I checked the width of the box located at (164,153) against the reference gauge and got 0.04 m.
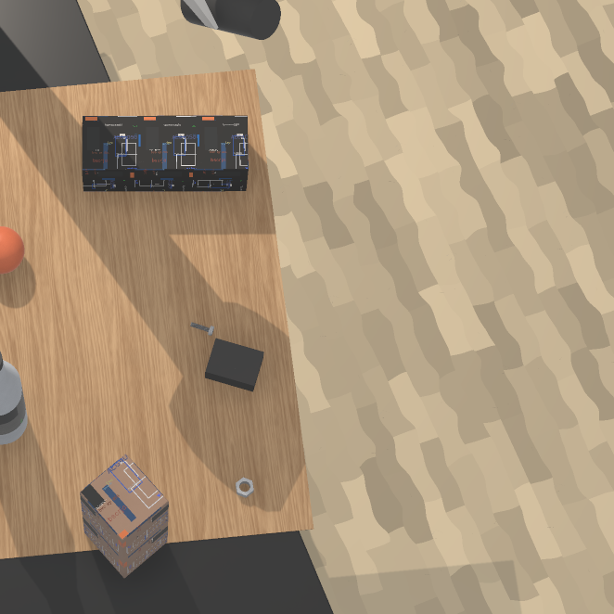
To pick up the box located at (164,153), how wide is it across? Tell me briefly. 0.04 m
